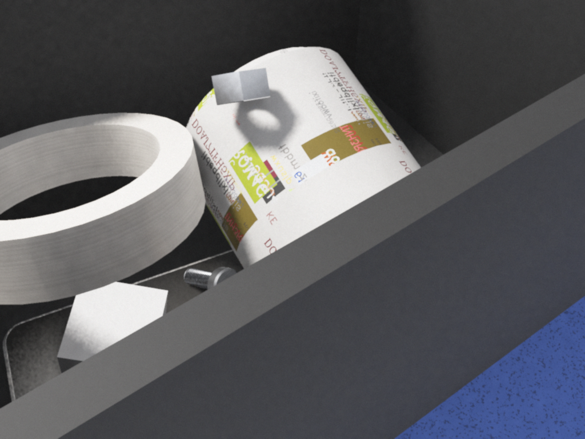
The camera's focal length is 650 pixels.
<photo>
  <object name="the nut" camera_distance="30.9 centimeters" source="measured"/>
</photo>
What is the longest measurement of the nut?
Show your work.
Distance = 30.9 cm, as given
Opposite edges: (214, 90), (268, 82)
Size in pixels = sqrt((268 - 214)**2 + (90 - 82)**2) = 55 px
Real size = distance * size in pixels / focal length = 30.9 * 55 / 650 = 2.6 cm
